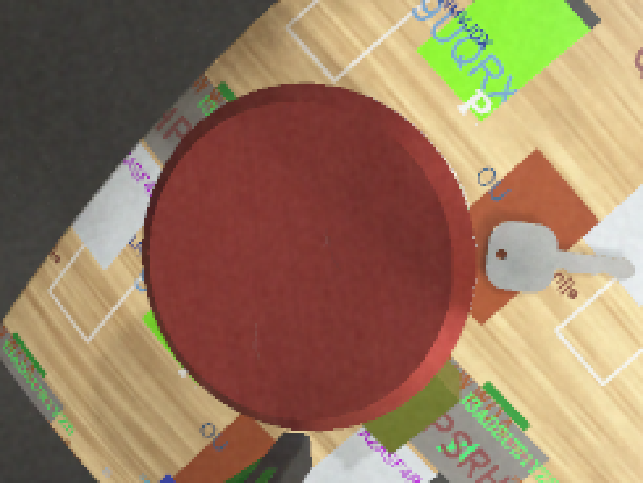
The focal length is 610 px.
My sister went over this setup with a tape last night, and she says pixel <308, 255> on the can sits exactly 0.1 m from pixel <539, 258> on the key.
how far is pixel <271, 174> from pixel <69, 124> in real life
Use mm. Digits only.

978

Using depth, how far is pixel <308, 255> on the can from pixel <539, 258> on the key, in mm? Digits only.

100

